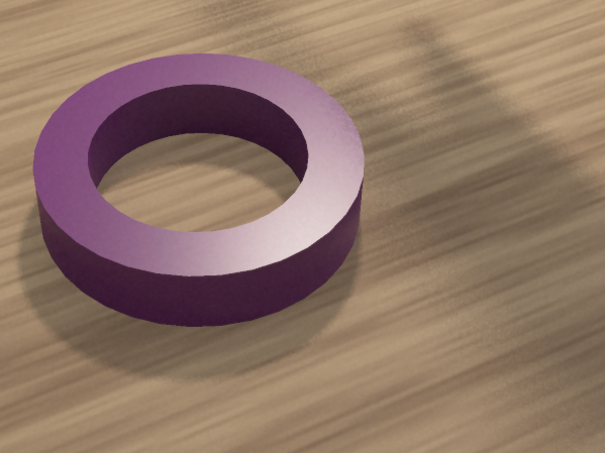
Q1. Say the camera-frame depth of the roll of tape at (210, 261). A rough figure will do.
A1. 15 inches or so.

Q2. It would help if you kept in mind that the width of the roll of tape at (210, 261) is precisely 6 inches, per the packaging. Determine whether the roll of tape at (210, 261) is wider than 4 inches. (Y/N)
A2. Y

